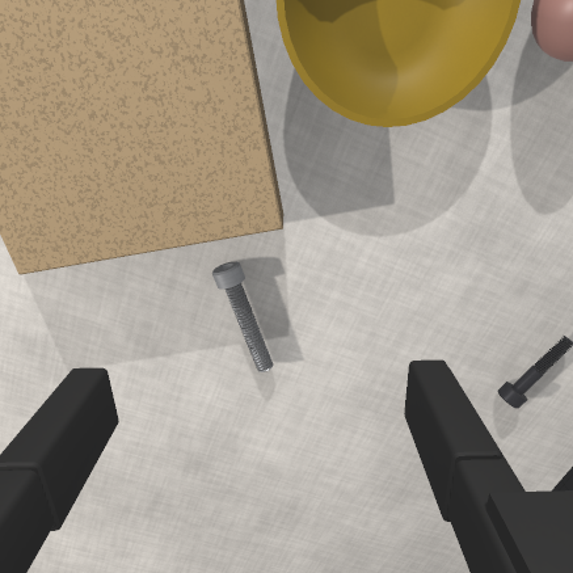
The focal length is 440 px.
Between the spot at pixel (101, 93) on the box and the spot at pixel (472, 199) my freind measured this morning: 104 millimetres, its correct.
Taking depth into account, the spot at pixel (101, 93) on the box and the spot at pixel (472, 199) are 104 millimetres apart.
